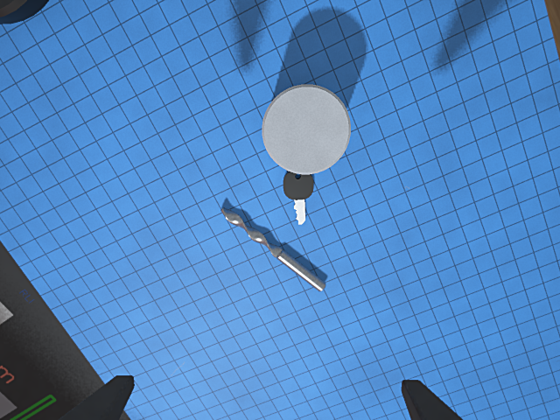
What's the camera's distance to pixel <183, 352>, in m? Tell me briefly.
The z-distance from the camera to pixel <183, 352> is 0.317m.
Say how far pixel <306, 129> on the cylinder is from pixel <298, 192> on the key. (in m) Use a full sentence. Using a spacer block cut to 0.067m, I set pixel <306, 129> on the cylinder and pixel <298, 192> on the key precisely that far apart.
In the real scene, pixel <306, 129> on the cylinder and pixel <298, 192> on the key are separated by 0.067m, point to point.
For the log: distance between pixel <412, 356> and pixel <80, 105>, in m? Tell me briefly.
As the crow flies, pixel <412, 356> to pixel <80, 105> is 0.306m.
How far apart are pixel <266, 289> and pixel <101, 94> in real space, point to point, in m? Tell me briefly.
Taking depth into account, pixel <266, 289> and pixel <101, 94> are 0.177m apart.
